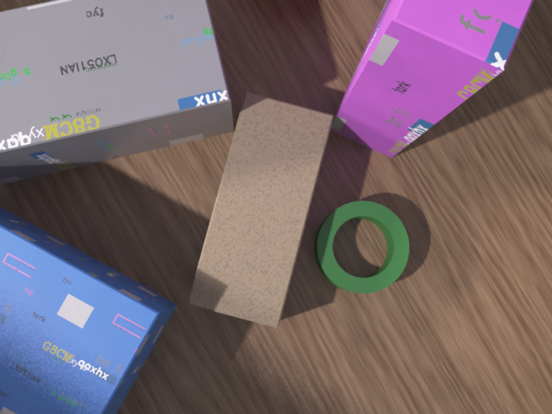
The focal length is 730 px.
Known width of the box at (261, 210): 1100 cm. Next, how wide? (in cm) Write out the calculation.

1100 cm can't be right, so I'll go by the picture.
Depth ≈ 35.7 cm
Opposite edges: (217, 198), (305, 221)
Apparent size = √((305 − 217)² + (221 − 198)²) = 91 px
Real size = depth × apparent size / focal length = 35.7 × 91 / 730 = 4.5 cm
